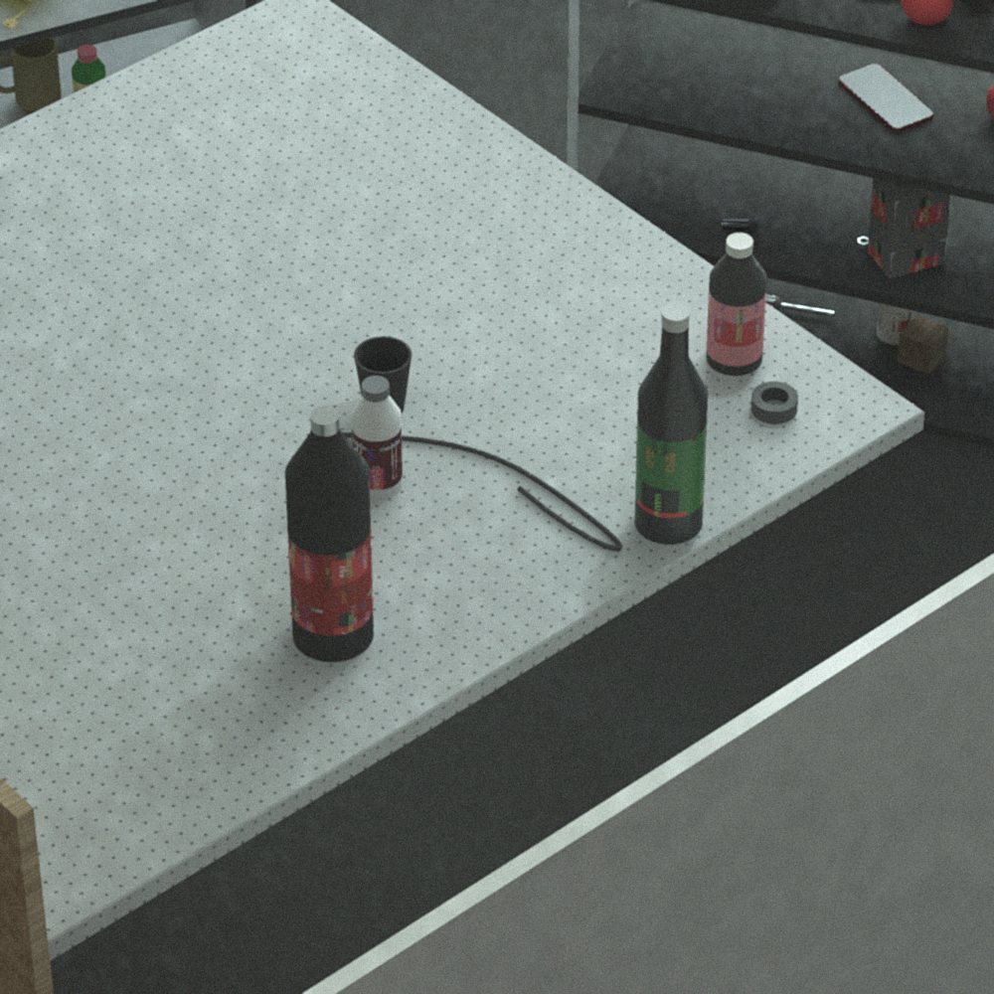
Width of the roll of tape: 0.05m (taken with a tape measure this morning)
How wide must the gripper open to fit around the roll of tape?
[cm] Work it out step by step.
Actual size: about 5.0 cm (given)
There's nothing to calculate: the width is 5.0 cm.
